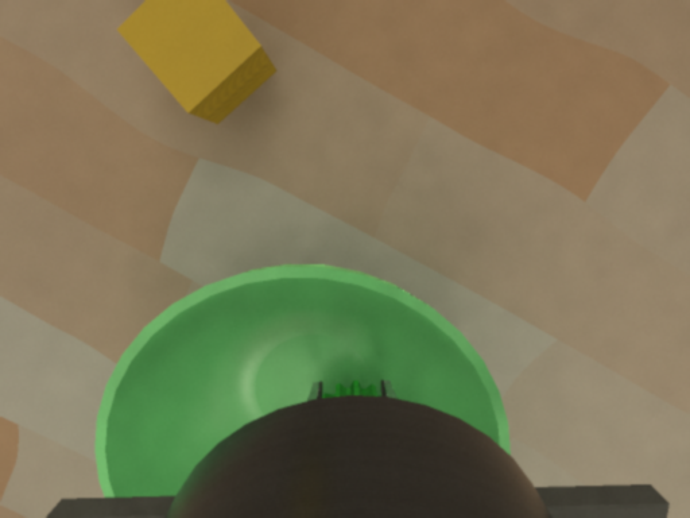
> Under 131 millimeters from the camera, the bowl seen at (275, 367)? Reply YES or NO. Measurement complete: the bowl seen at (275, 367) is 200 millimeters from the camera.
NO.
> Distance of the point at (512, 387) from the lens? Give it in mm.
209 millimeters.
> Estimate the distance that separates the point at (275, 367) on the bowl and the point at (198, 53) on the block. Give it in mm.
142 millimeters.
